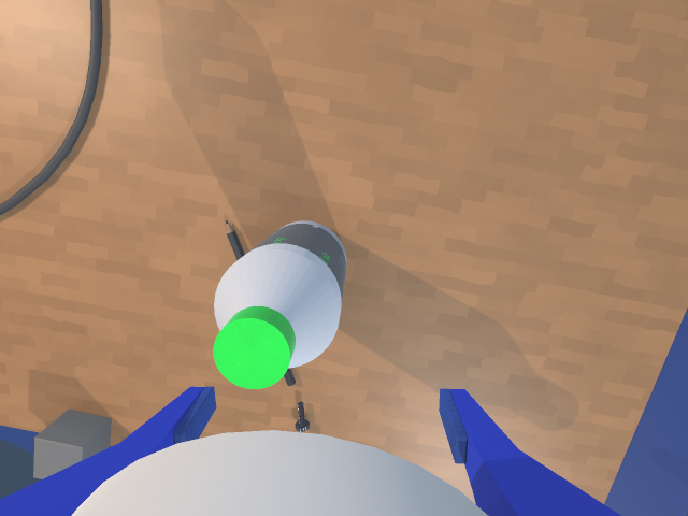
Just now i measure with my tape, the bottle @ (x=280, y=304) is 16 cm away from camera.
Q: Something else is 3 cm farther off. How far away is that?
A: 19 cm.
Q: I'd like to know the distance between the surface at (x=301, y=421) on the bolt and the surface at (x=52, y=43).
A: 32.6 cm.
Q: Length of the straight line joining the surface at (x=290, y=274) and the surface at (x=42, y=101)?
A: 24.2 cm.
